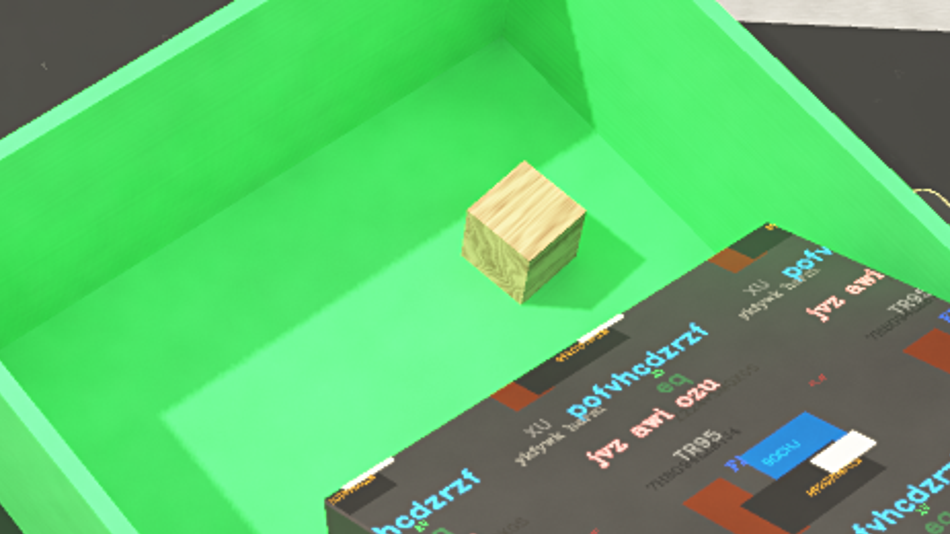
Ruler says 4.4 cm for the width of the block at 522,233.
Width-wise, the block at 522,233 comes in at 4.4 cm.
